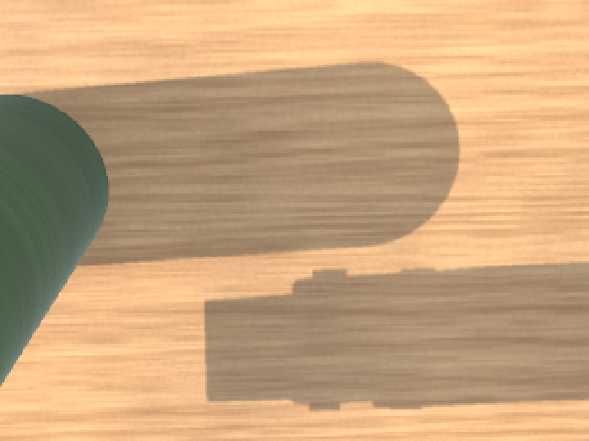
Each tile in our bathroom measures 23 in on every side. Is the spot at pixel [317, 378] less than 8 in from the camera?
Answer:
yes
